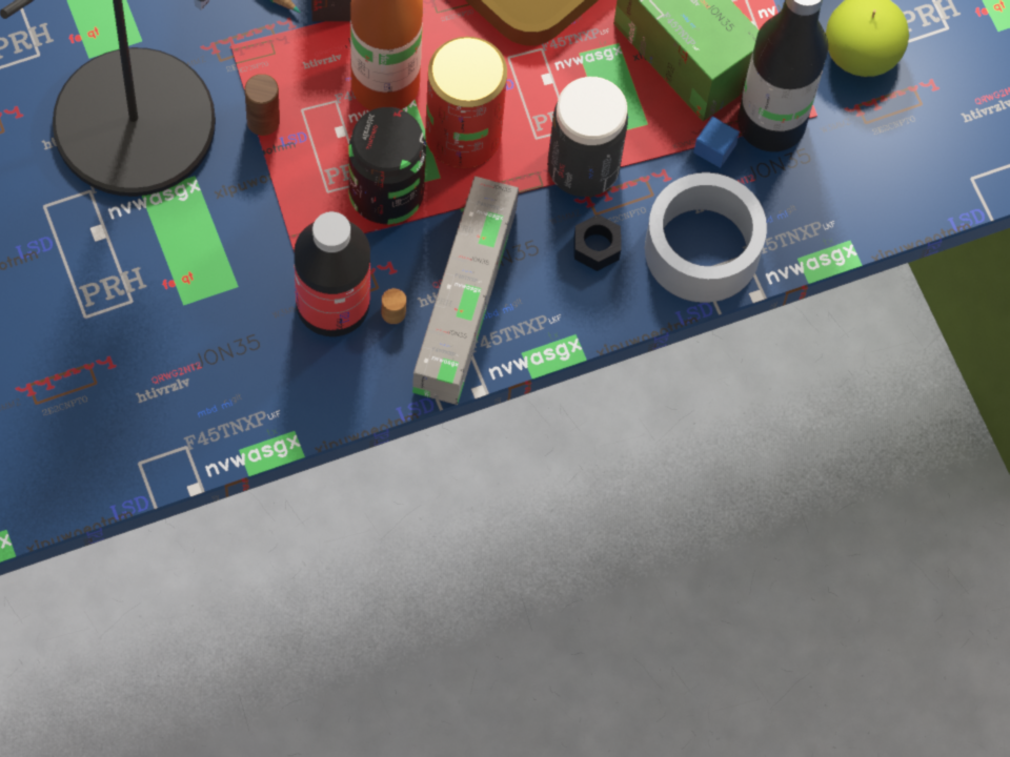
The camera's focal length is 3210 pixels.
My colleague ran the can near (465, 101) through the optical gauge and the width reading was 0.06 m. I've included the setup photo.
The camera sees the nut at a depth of 2.53 m.
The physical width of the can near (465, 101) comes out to 0.06 m.
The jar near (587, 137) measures 0.06 m across.
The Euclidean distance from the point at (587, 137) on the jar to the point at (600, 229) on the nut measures 0.1 m.
